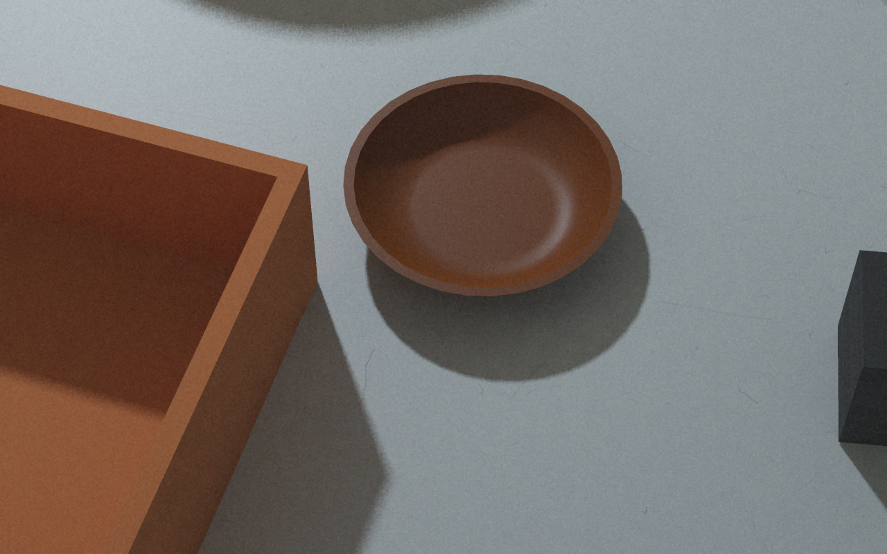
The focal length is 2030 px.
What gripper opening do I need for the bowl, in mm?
79 millimetres
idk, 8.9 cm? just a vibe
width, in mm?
79 millimetres
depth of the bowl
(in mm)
593 millimetres
